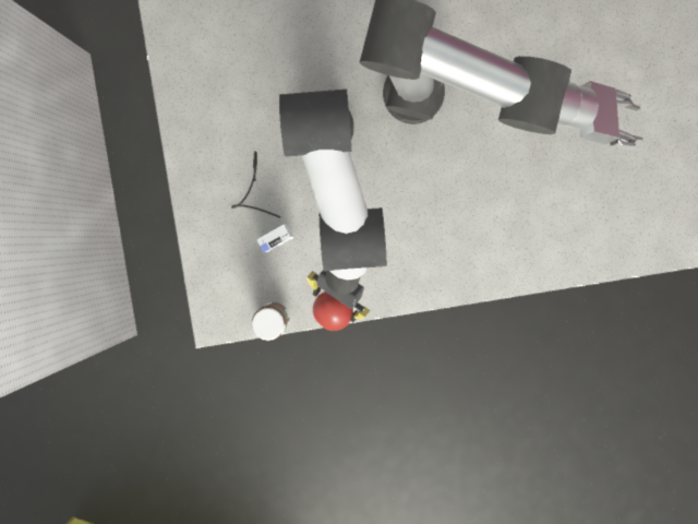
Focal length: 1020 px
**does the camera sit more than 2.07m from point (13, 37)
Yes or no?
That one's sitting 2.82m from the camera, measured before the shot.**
Yes

